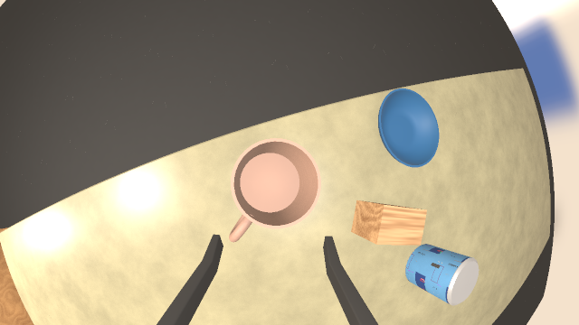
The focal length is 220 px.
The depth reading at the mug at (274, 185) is 28.4 centimetres.
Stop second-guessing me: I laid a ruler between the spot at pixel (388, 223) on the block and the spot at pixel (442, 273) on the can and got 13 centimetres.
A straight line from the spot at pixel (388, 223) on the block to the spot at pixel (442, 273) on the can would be 13 centimetres long.
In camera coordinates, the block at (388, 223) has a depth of 24 centimetres.
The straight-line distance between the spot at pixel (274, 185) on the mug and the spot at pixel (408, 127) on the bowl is 24.2 centimetres.
